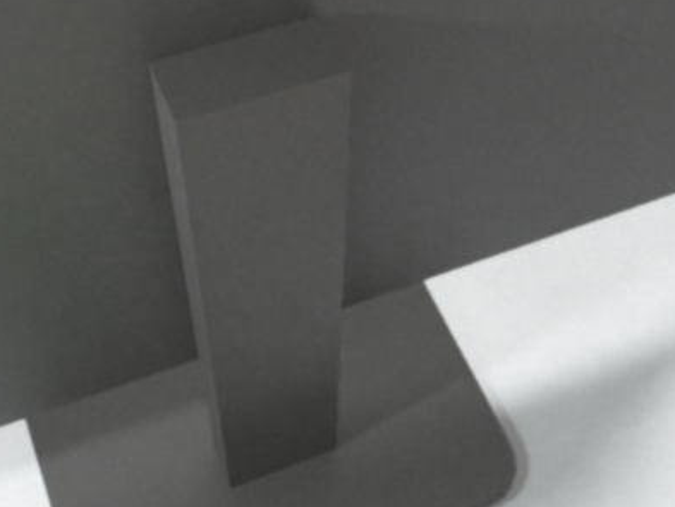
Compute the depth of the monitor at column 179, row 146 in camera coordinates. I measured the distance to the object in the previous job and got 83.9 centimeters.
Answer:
33.7 centimeters
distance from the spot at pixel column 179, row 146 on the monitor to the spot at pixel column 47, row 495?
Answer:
27.5 centimeters
